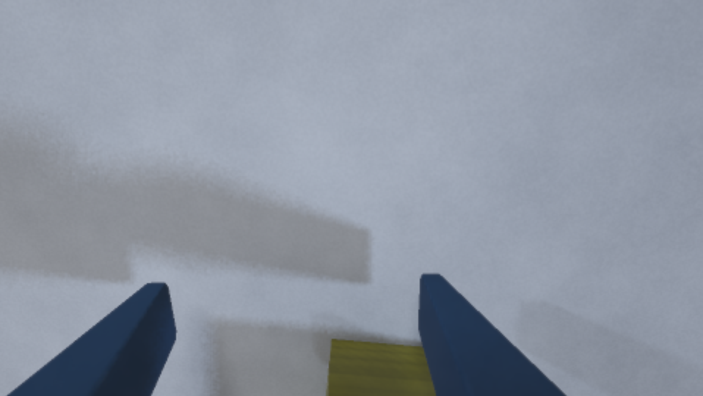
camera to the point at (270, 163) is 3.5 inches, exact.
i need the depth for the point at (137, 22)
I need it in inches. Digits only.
3.1
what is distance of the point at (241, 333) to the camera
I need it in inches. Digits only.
4.1
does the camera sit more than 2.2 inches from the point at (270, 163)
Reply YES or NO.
YES
